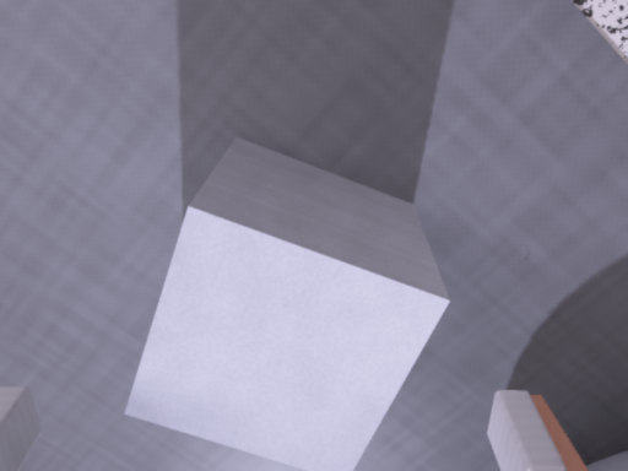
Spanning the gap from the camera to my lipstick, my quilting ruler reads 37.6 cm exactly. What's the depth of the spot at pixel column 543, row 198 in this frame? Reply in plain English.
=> The depth of the spot at pixel column 543, row 198 is 15.8 cm.
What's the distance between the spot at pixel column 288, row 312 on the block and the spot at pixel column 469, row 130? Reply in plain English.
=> A straight line from the spot at pixel column 288, row 312 on the block to the spot at pixel column 469, row 130 would be 7.7 cm long.
